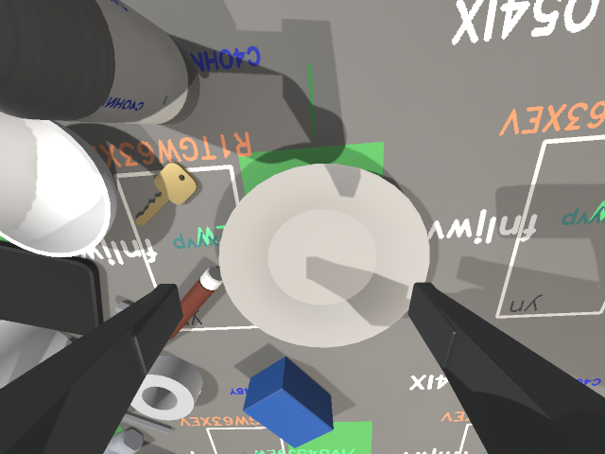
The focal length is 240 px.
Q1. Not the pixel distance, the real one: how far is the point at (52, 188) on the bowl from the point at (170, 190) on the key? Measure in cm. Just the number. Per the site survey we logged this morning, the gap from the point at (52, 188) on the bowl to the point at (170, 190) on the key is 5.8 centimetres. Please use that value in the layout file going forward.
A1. 5.8

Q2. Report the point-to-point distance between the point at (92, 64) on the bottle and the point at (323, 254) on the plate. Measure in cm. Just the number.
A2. 10.6

